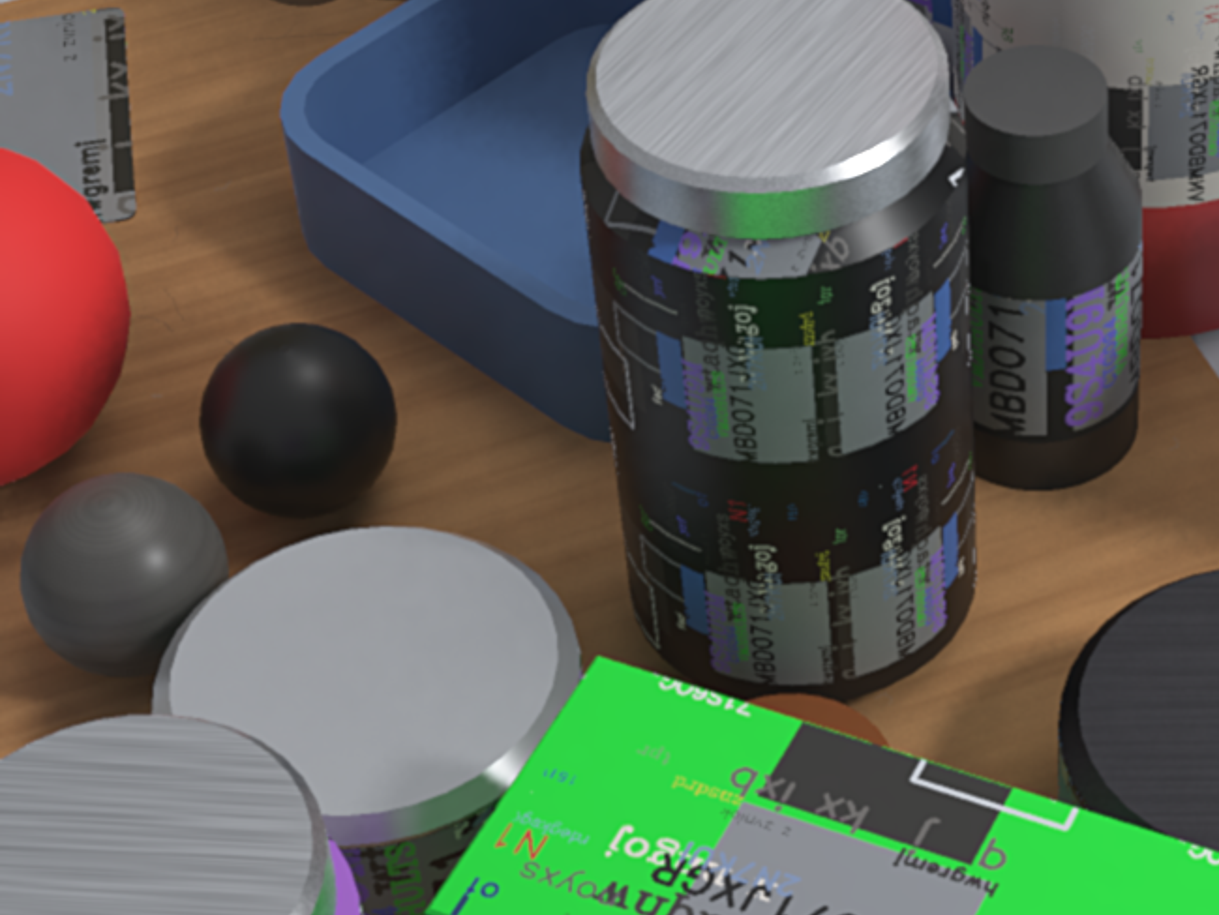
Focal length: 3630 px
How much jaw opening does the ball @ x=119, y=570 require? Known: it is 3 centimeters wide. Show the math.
Physical size ≈ 3.0 cm, as given
So the width is 3.0 cm.
